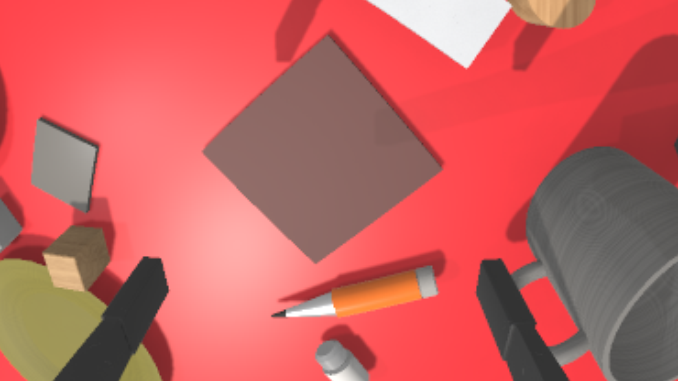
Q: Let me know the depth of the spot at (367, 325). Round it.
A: ~27 centimeters
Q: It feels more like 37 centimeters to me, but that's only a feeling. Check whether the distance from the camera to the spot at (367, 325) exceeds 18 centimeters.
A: yes
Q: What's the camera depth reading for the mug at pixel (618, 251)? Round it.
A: ~15 centimeters
